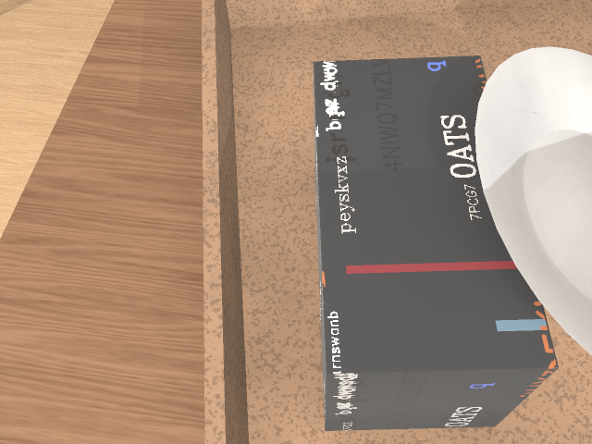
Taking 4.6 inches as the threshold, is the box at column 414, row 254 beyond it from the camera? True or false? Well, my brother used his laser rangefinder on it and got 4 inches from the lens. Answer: false
